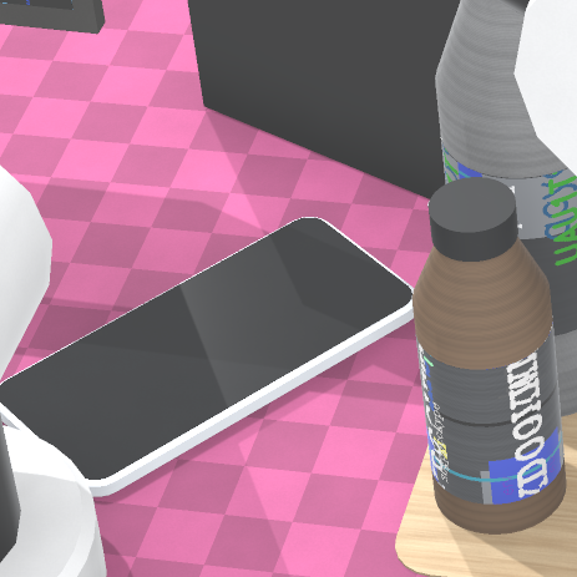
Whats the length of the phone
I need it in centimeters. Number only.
15.1

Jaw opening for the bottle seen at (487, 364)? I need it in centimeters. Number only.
4.7

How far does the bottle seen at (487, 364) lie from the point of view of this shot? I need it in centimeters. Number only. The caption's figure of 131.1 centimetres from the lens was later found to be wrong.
119.4

